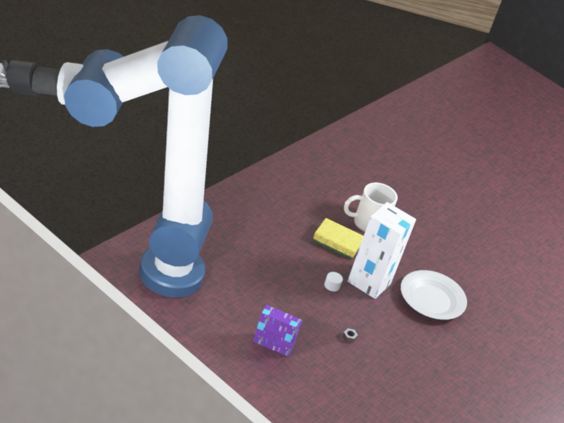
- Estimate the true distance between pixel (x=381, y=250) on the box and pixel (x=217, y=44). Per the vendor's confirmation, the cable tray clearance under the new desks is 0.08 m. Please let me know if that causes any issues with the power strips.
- 0.62 m.
